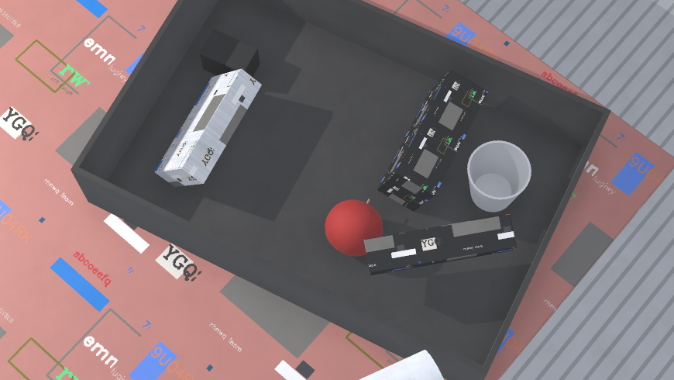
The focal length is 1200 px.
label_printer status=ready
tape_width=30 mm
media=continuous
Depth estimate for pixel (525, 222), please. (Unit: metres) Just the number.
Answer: 1.67
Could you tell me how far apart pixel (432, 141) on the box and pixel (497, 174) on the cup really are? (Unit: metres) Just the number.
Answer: 0.14
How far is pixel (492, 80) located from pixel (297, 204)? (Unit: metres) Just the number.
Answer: 0.32
